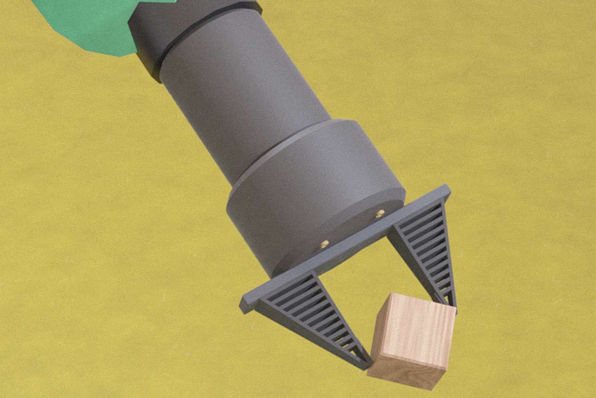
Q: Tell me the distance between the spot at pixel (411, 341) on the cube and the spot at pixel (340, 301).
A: They're about 2107 mm apart.
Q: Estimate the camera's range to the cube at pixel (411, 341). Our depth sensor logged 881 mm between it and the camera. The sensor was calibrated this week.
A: I'll go with the given 881 mm.
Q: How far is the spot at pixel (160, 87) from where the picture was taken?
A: Depth: 3565 mm.
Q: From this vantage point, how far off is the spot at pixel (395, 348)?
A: Depth: 878 mm.
